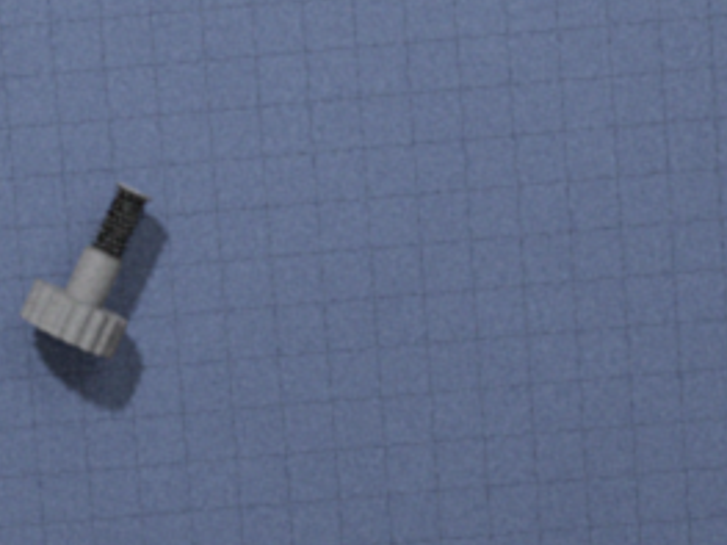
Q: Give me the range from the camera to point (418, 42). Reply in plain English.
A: It's about 44.8 centimetres away.
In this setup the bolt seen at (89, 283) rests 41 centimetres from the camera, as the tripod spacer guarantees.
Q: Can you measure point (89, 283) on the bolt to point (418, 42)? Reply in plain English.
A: Straight line: 9.4 centimetres.
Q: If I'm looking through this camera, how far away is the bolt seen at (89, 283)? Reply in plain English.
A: It's 41 centimetres, as stated.
